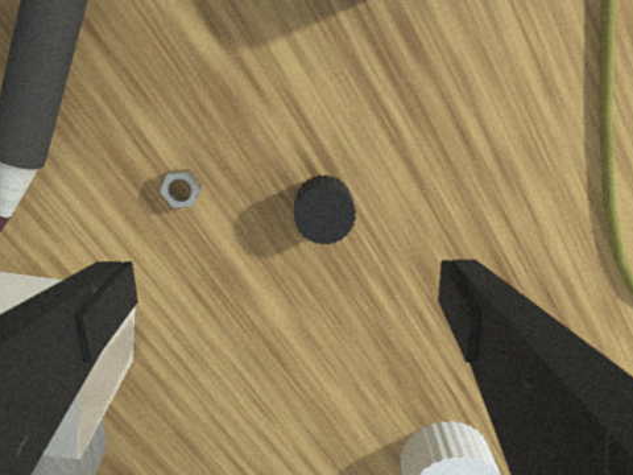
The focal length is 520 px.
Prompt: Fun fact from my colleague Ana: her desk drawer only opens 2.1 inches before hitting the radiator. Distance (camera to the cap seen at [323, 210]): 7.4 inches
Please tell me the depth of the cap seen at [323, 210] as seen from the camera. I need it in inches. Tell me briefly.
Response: According to the information above, 7.4 inches.

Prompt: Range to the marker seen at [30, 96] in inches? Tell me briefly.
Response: Depth: 6.7 inches.

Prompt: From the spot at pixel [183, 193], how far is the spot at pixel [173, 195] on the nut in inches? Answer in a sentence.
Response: It comes to 0.2 inches.

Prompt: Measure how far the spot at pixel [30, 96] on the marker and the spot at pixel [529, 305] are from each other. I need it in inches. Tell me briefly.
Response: 6.4 inches

